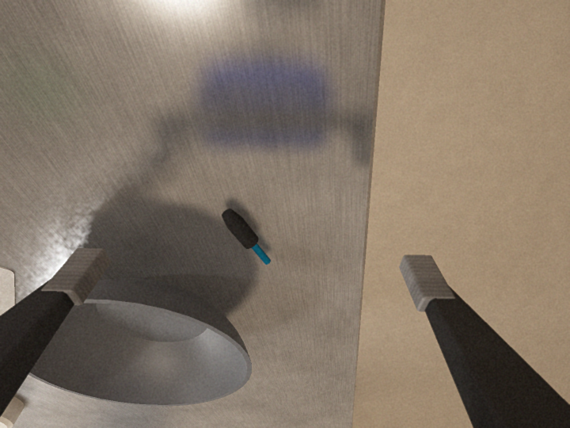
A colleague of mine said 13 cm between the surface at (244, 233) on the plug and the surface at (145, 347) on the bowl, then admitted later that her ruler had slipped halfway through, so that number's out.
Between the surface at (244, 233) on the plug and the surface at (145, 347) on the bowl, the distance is 14.5 cm.
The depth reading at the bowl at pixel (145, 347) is 21.1 cm.
